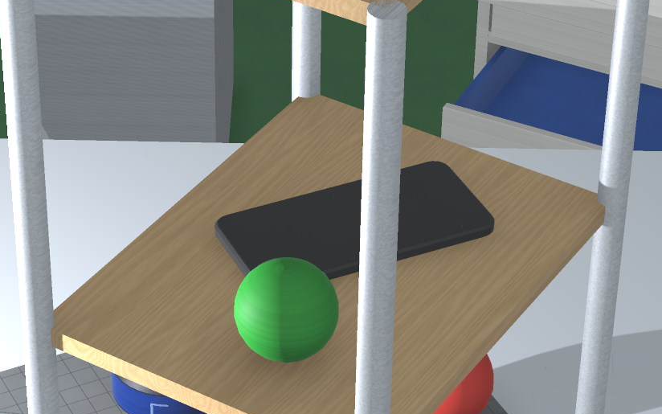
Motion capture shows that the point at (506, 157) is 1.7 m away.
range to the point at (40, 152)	1.1 m
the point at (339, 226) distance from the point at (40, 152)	0.2 m
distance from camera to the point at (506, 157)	1.7 m
